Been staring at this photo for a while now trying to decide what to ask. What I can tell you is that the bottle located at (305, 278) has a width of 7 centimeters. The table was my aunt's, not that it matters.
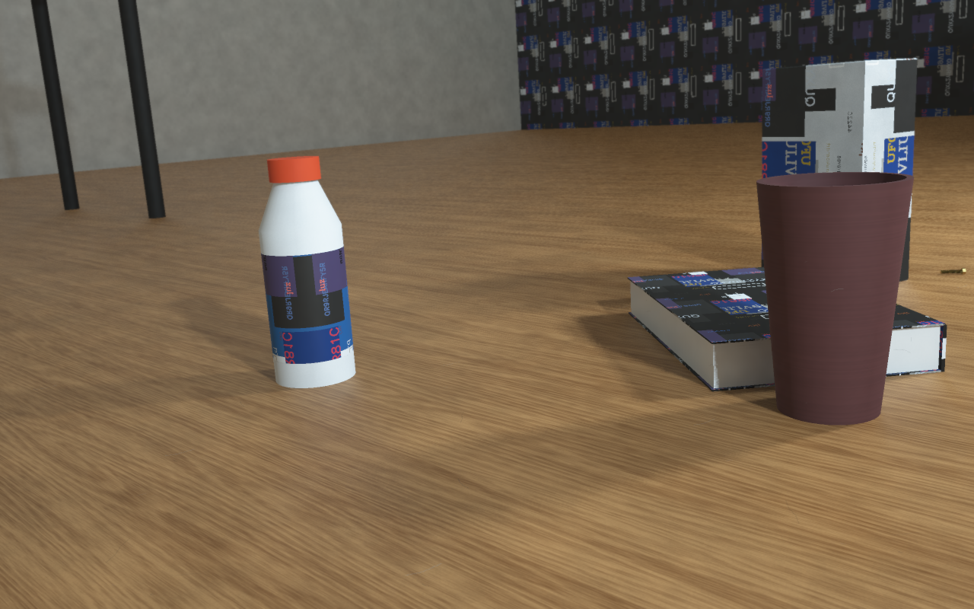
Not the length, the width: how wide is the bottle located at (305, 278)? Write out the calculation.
Actual size = 7.0 cm (given)
So the width is 7.0 cm.
